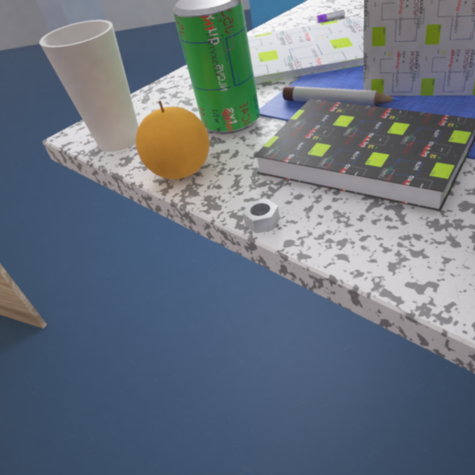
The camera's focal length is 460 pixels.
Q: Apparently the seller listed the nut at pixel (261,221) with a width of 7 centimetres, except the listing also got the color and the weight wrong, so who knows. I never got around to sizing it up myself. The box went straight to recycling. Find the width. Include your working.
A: Depth ≈ 37.6 cm
Opposite edges: (244, 219), (278, 212)
Span in pixels = √((278 − 244)² + (219 − 212)²) = 35 px
Physical span = depth × span in pixels / focal length = 37.6 × 35 / 460 = 2.9 cm
